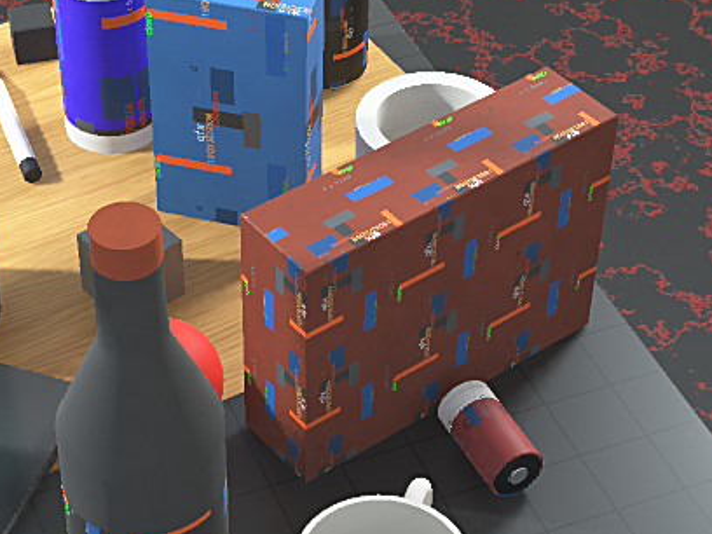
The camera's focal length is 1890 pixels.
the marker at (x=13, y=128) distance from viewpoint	126.8 cm
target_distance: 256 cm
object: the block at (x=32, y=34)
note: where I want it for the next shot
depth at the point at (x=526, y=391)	111.6 cm
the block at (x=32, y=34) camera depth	132.7 cm
